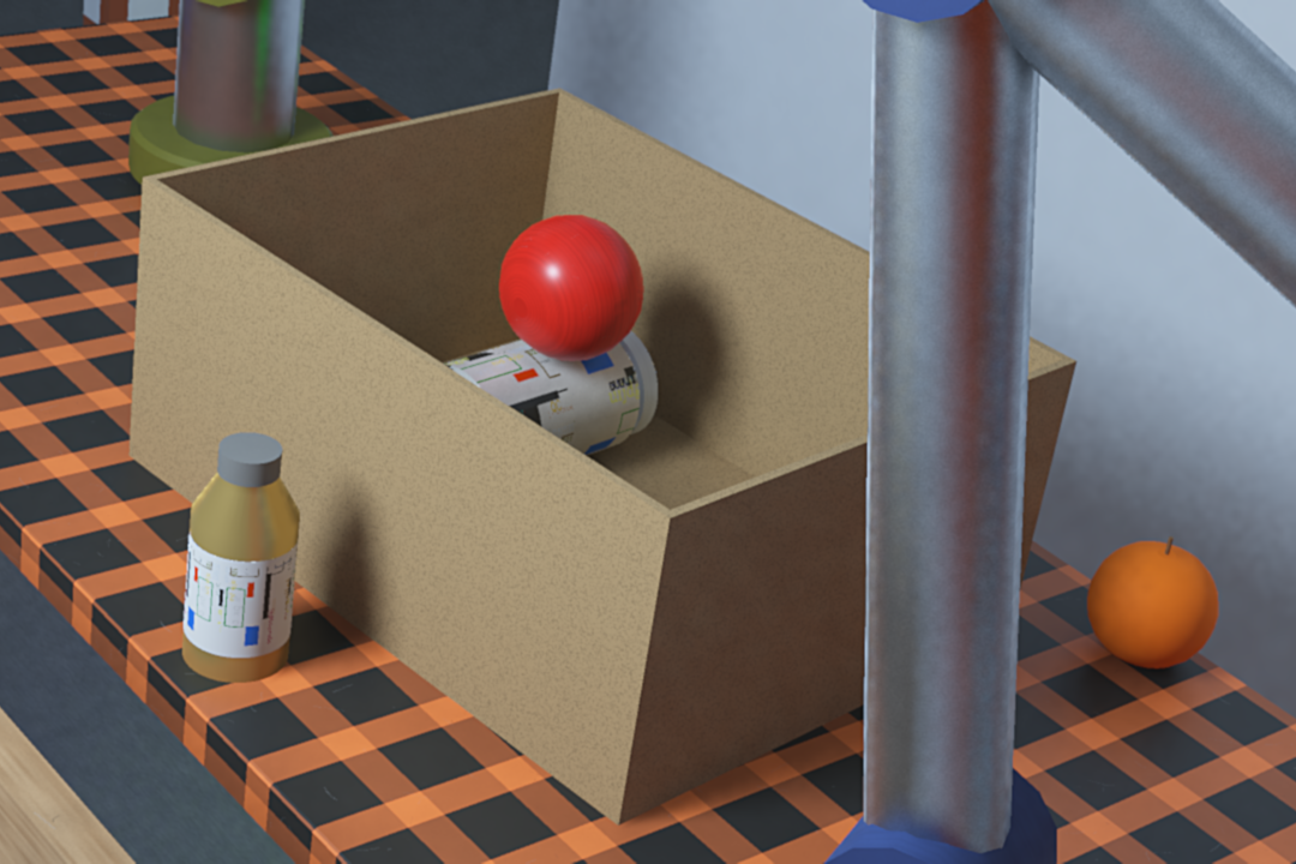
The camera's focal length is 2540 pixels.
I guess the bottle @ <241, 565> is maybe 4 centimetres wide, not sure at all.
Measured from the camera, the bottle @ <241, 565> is 122 centimetres away.
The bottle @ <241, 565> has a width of 5 centimetres.
